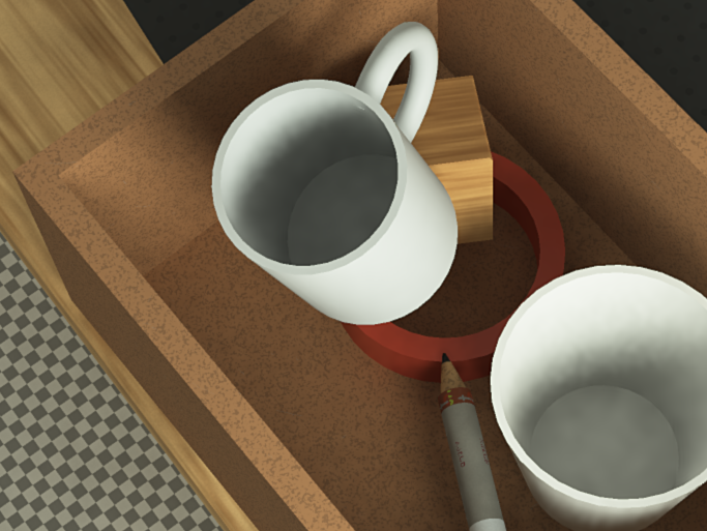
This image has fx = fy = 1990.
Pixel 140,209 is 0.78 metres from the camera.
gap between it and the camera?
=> It's 0.78 metres.
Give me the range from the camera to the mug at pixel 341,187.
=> The depth is 0.746 metres.
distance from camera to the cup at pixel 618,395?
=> That's 0.792 metres.
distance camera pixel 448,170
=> The depth is 0.751 metres.
